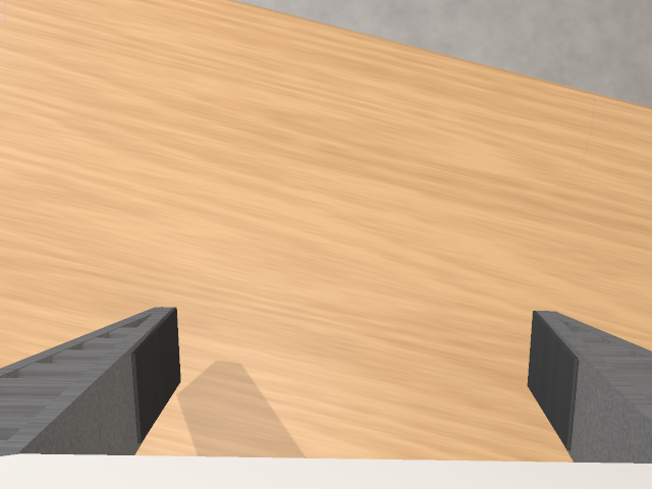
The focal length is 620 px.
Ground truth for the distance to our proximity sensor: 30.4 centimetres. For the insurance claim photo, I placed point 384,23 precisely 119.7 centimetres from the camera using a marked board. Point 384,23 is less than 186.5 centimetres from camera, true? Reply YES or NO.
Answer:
YES
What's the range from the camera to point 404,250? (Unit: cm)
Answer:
15.3
